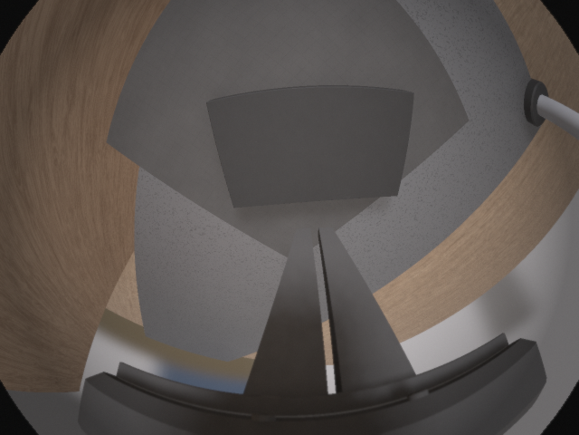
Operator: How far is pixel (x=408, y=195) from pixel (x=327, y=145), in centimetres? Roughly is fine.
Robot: 16 cm
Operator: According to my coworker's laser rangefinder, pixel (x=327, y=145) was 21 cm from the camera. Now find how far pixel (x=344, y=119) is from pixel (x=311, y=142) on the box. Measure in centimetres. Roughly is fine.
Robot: 4 cm
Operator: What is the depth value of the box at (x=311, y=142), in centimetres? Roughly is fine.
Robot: 21 cm
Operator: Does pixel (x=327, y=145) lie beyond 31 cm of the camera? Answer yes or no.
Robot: no
